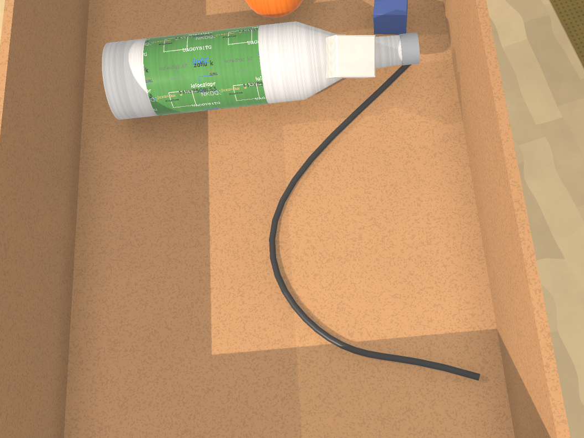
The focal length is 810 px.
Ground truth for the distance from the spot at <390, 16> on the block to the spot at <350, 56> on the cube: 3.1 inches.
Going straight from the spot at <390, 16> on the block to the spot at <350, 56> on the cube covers 3.1 inches.
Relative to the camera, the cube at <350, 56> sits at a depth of 21.6 inches.
